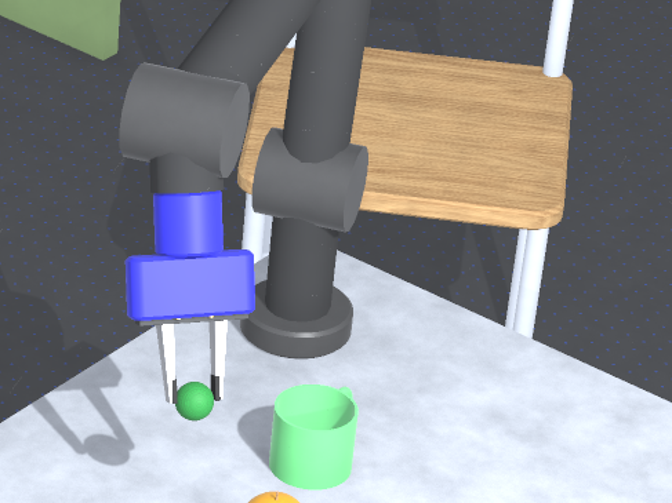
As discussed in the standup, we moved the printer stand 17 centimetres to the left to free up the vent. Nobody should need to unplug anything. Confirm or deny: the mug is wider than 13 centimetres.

nope

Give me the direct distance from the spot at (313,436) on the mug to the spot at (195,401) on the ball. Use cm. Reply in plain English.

19 centimetres

